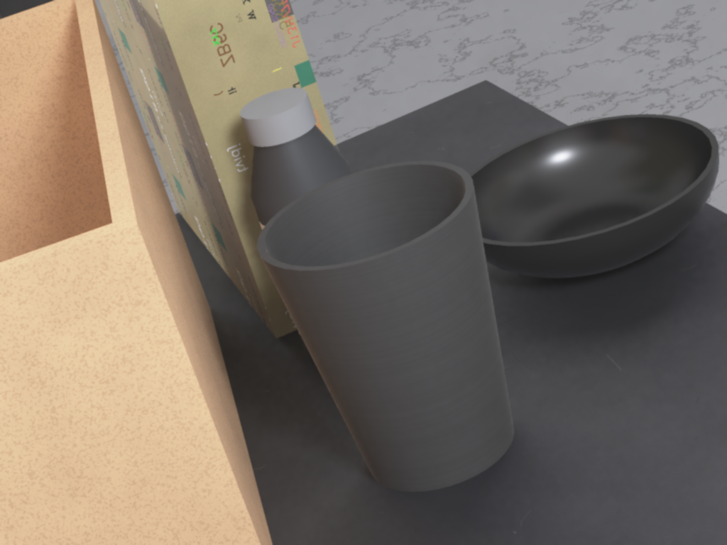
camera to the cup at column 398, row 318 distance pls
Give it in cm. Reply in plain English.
Close to 72.5 cm.

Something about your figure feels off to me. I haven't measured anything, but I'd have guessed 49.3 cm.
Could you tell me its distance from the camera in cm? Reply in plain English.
Somewhere near 72.5 cm.

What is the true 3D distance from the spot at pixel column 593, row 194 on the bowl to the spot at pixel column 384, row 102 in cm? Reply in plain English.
Roughly 266.3 cm in a straight line.

